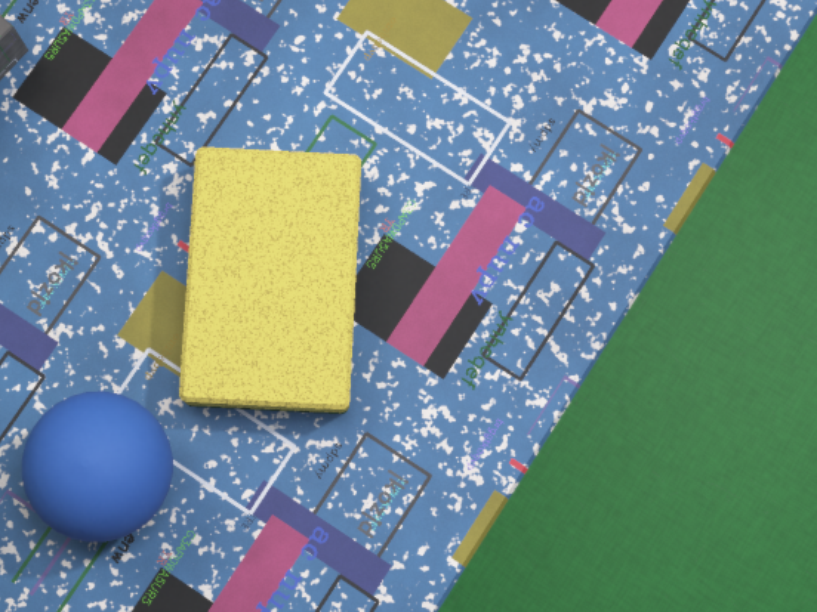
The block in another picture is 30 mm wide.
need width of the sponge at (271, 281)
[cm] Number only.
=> 7.3
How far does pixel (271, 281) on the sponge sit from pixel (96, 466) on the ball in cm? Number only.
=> 11.2
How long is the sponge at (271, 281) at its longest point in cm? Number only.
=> 11.4
